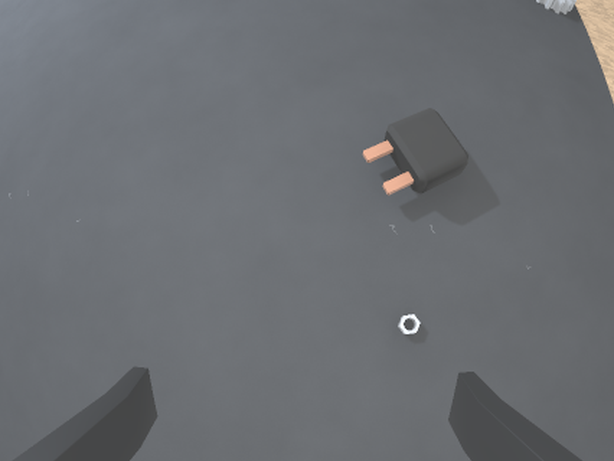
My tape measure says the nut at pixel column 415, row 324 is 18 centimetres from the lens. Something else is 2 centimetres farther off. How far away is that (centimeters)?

20

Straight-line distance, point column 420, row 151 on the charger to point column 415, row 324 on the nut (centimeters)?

9

